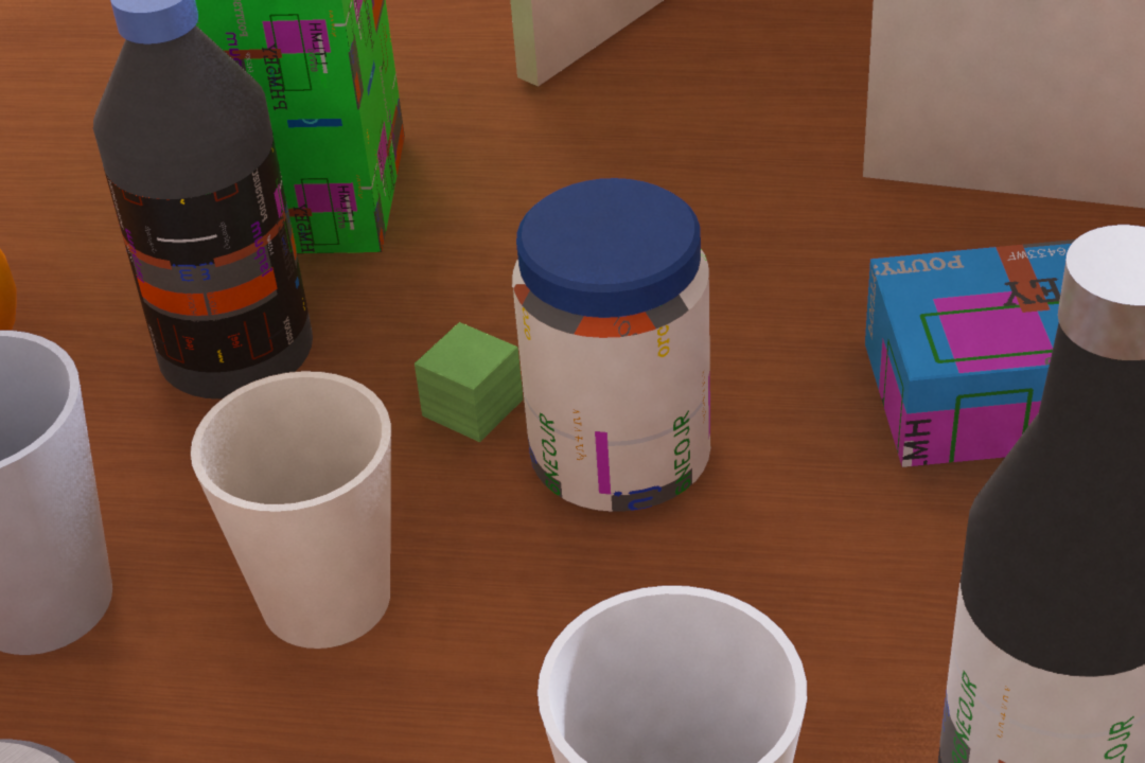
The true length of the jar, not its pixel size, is 12.5 centimeters.
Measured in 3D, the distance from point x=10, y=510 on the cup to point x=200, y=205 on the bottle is 14.9 centimeters.
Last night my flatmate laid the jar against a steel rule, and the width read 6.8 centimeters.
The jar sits 63.8 centimeters from the camera.
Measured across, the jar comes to 6.8 centimeters.
